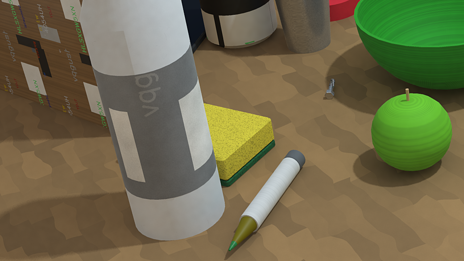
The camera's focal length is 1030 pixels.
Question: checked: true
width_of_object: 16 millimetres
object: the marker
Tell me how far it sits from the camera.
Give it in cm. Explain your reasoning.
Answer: True size = 1.6 cm (from the question)
Endpoints: (256, 195), (273, 207)
Apparent size = sqrt((273 - 256)^2 + (207 - 195)^2) = 21 px
Depth = focal length * true size / apparent size = 1030 * 1.6 / 21 = 78.5 cm
